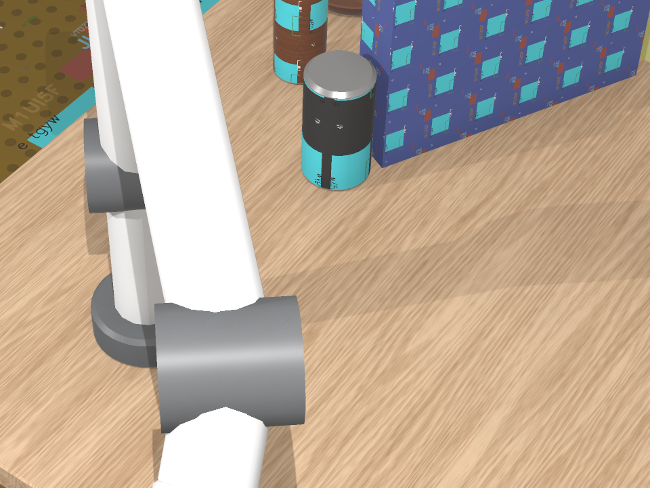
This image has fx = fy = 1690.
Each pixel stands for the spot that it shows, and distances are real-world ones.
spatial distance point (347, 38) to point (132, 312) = 46.5 centimetres.
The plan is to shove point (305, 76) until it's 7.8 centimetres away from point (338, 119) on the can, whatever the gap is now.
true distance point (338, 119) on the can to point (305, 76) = 4.8 centimetres.
